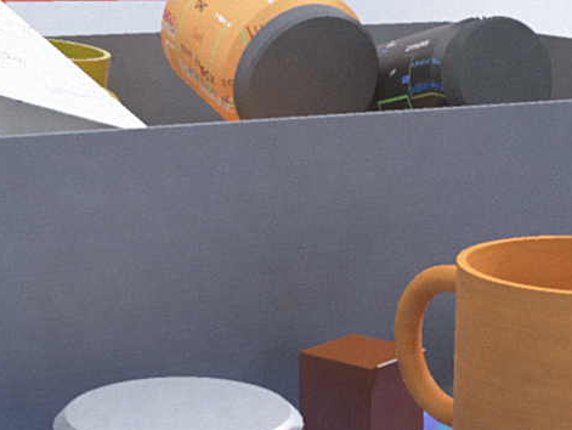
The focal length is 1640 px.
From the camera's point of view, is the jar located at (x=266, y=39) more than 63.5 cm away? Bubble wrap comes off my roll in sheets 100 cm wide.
Yes
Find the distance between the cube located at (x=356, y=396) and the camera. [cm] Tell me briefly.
I'd say 61.6 cm.
